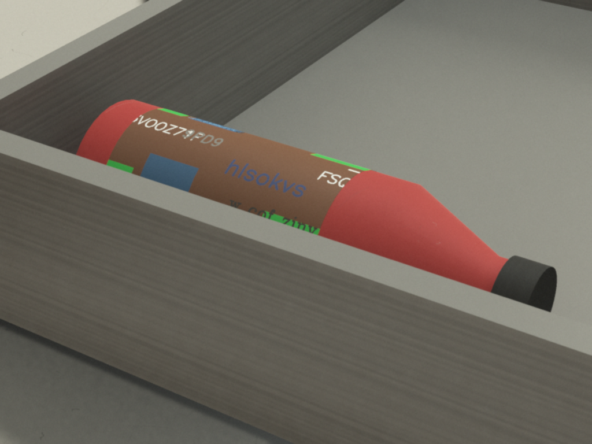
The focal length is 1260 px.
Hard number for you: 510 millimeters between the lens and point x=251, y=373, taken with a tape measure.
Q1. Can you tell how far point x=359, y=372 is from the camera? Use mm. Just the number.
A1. 475

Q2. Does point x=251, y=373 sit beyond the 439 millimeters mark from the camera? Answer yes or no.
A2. Yes.

